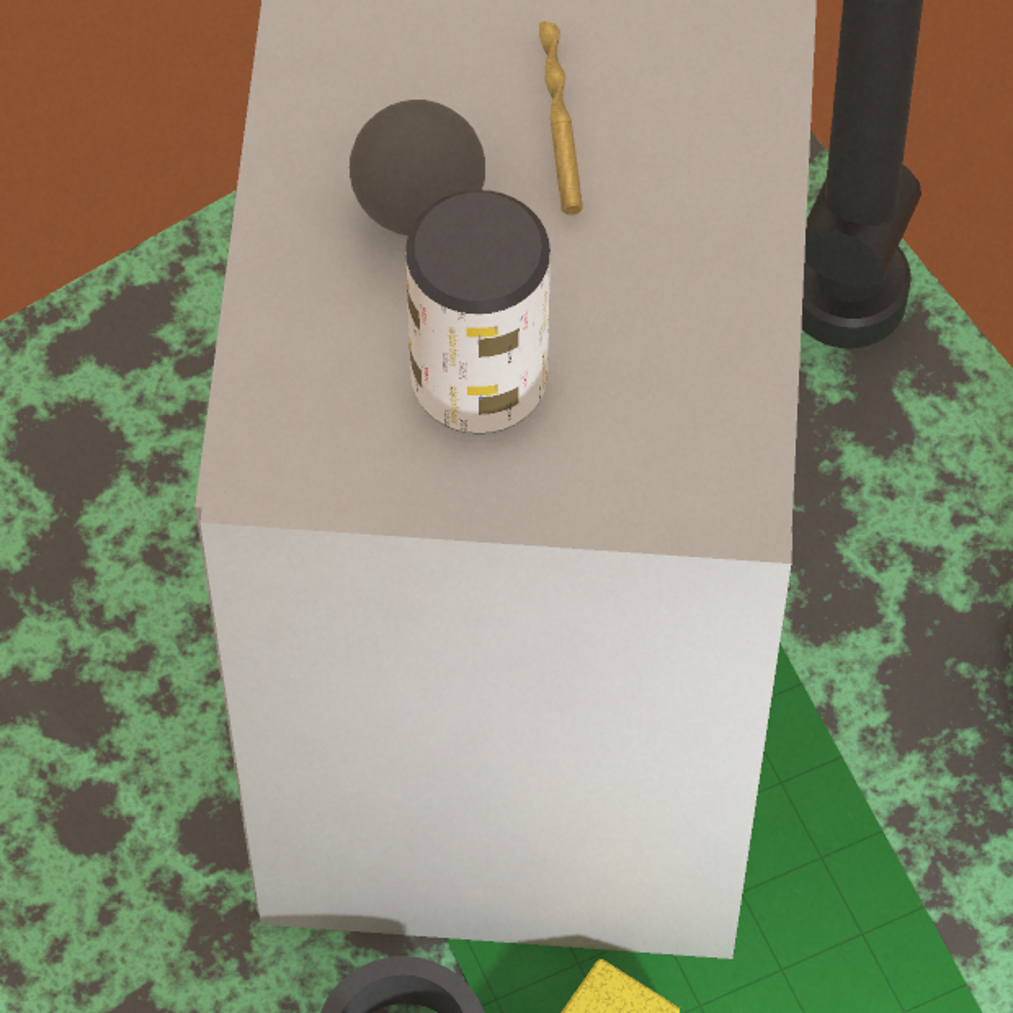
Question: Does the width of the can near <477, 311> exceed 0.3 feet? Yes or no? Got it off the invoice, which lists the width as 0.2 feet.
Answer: no

